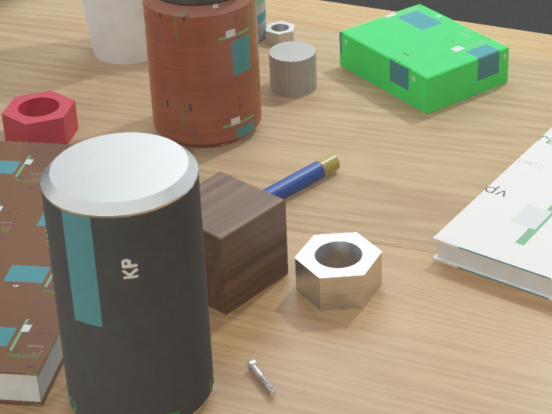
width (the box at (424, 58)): 10.1 centimeters.
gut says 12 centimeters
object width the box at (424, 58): 10.1 centimeters.
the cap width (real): 3 centimeters.
